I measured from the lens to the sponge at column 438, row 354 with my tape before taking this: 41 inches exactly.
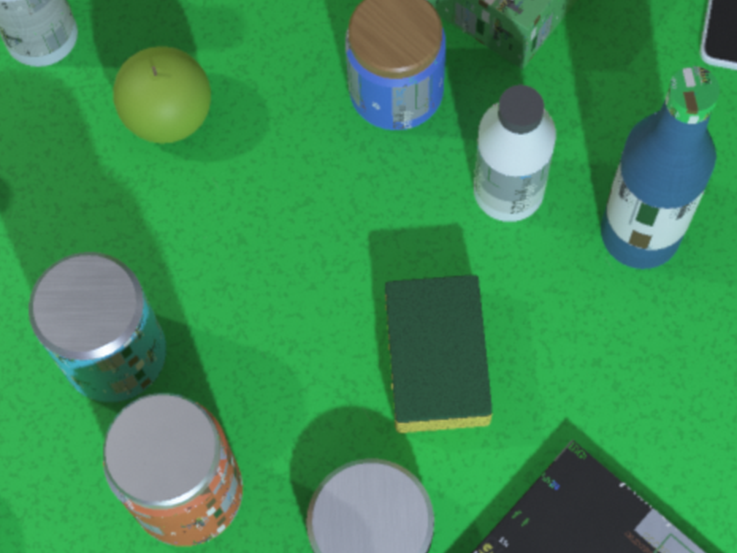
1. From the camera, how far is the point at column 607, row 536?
The depth is 40 inches.
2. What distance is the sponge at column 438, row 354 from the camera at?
The depth is 41 inches.
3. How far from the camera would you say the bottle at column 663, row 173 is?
38 inches.
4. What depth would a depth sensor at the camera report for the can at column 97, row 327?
It's 38 inches away.
